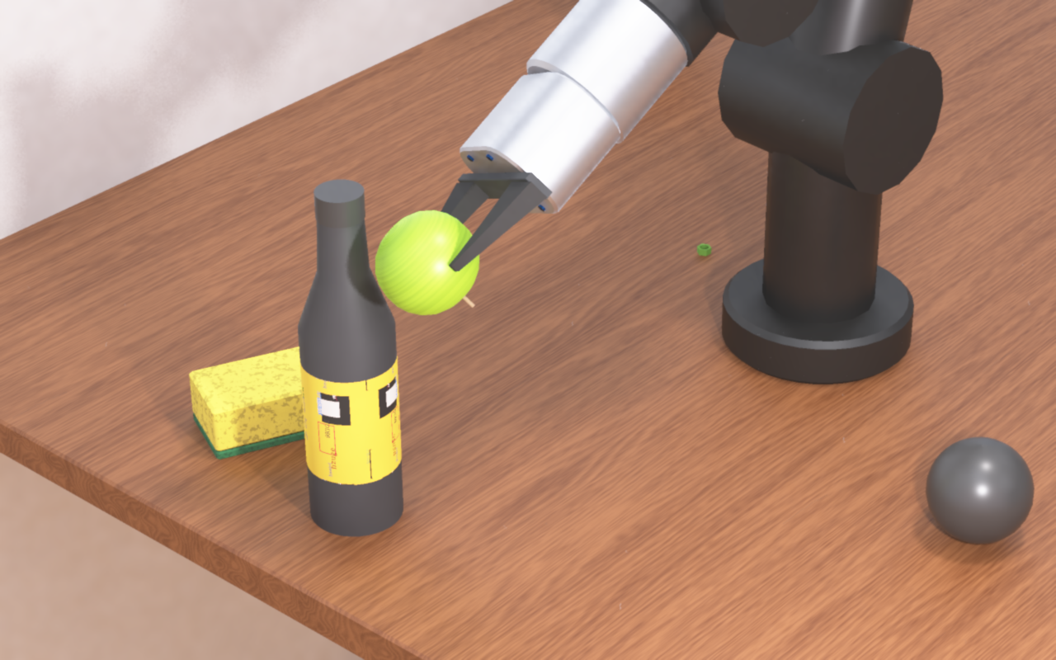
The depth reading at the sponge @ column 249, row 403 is 160 centimeters.
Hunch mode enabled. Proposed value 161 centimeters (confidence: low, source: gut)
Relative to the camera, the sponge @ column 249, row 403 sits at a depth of 160 centimeters.
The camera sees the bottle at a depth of 147 centimeters.
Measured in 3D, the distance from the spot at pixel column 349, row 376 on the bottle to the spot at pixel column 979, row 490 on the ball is 39 centimeters.
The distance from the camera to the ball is 148 centimeters.
